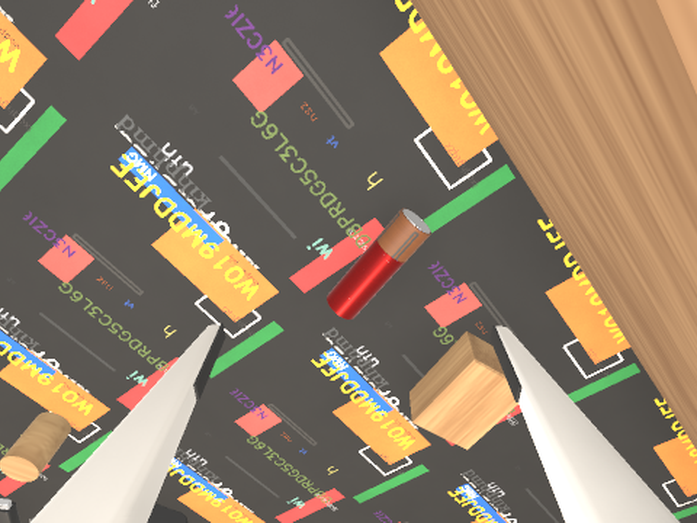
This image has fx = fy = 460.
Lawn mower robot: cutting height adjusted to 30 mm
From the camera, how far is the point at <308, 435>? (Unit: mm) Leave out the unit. 345
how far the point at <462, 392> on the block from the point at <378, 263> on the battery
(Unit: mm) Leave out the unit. 99
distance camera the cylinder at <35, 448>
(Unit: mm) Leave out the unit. 320
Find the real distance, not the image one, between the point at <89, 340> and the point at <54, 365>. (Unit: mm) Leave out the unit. 38
